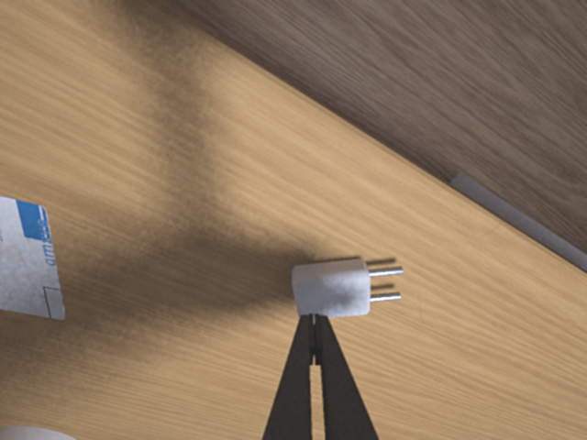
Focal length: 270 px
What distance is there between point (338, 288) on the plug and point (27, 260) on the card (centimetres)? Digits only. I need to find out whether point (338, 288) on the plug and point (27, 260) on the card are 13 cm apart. 17.1
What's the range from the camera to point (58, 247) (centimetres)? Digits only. 14.6
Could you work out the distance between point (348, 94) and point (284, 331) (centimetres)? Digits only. 70
